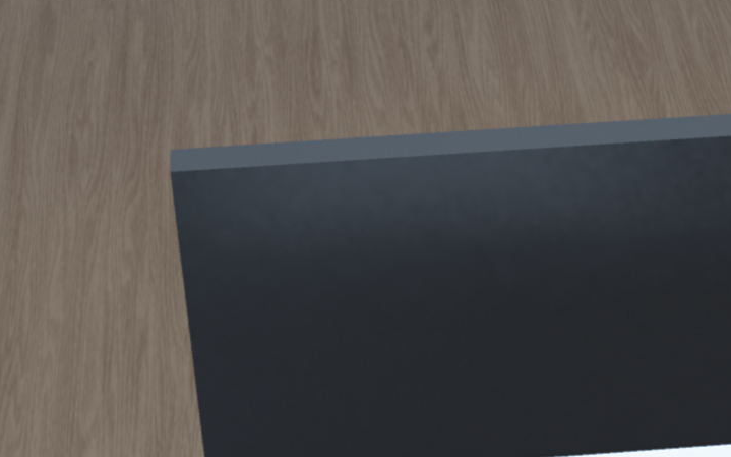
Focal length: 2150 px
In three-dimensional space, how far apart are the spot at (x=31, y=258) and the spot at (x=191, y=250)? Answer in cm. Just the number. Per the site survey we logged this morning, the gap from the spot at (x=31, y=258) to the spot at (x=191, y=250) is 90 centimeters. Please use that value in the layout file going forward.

90

